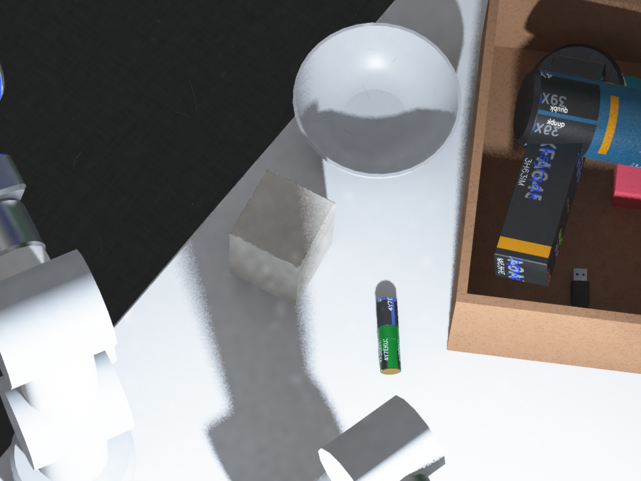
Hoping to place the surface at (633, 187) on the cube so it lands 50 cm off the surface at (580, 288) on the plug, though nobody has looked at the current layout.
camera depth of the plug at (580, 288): 275 cm
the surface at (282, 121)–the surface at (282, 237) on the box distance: 91 cm
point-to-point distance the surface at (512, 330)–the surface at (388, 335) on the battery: 11 cm
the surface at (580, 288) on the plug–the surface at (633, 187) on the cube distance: 10 cm
